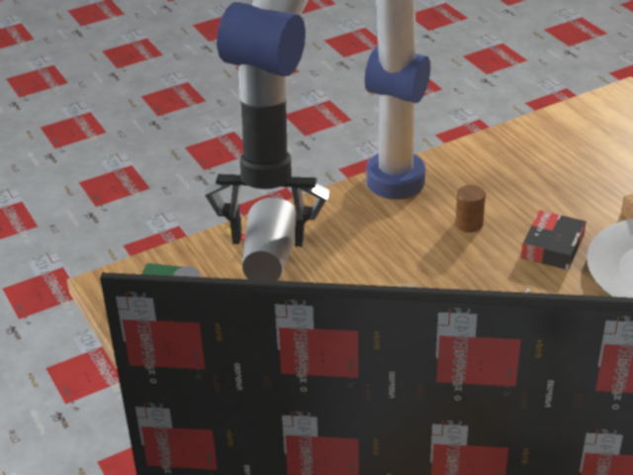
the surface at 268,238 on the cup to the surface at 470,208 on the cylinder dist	415 millimeters.
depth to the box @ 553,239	1679 millimeters.
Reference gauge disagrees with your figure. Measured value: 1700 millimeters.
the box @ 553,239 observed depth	1700 millimeters.
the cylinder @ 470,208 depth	1733 millimeters.
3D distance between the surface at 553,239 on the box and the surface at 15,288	1466 millimeters.
